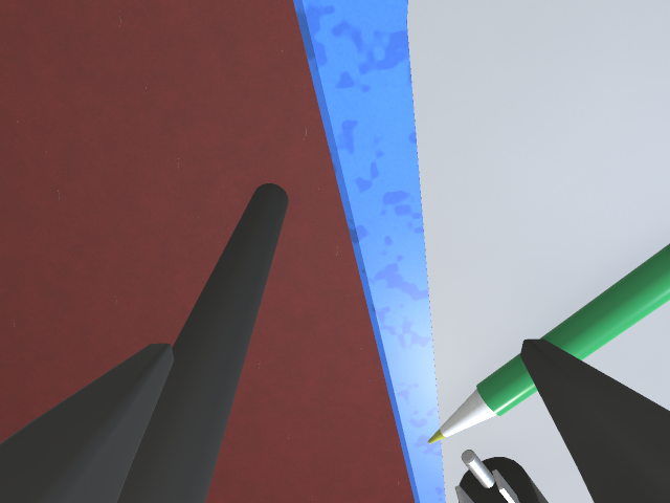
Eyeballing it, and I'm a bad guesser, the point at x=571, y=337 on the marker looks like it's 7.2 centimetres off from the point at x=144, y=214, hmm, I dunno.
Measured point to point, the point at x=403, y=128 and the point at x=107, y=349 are 140.9 centimetres apart.
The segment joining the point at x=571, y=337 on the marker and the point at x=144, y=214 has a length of 112.9 centimetres.
